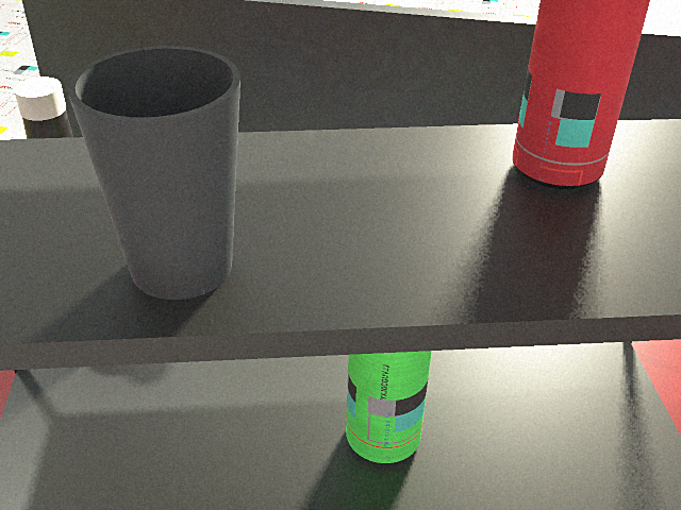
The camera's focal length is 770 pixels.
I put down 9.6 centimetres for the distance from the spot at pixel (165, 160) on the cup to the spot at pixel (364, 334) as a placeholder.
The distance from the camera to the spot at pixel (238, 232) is 40.5 centimetres.
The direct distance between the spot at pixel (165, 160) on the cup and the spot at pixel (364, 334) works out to 11.9 centimetres.
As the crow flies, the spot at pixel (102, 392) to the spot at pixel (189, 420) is 7.5 centimetres.
